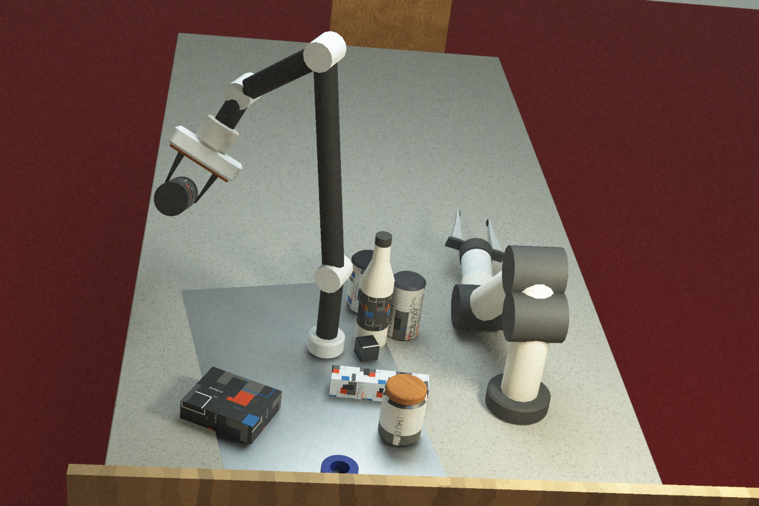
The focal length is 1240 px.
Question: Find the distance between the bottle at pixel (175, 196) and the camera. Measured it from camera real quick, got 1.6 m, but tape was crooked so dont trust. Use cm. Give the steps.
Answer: Real size ≈ 5.8 cm
Opposite edges: (168, 181), (183, 211)
Size in pixels = sqrt((183 - 168)^2 + (211 - 181)^2) = 34 px
Distance = focal length * real size / size in pixels = 1240 * 5.8 / 34 = 211.5 cm
